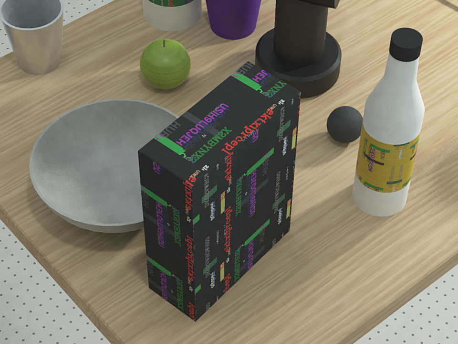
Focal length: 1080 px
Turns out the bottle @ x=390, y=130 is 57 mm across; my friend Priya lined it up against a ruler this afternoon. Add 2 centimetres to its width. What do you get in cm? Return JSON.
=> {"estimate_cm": 7.7}
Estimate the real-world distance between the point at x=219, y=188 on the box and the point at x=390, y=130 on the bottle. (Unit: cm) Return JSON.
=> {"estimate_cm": 20.3}
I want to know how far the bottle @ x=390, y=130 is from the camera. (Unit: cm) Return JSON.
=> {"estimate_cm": 105}
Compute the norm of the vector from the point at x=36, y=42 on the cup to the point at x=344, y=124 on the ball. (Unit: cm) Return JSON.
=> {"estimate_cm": 36.7}
